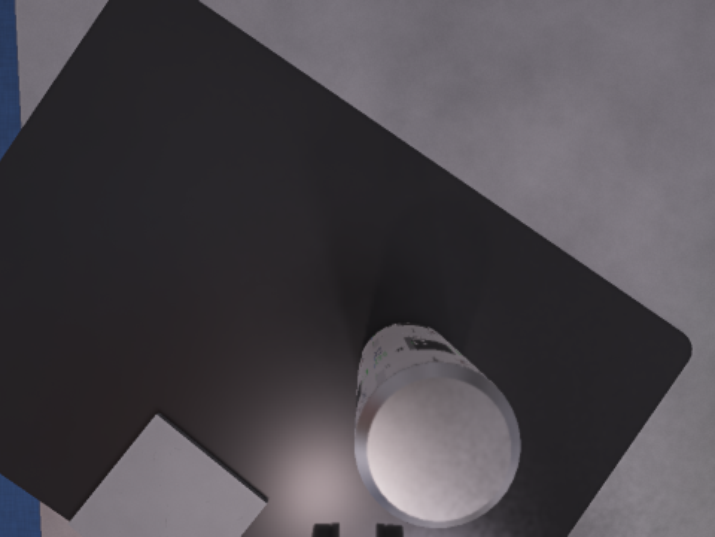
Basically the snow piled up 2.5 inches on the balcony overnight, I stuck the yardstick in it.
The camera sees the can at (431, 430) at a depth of 6.9 inches.
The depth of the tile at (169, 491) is 12.1 inches.
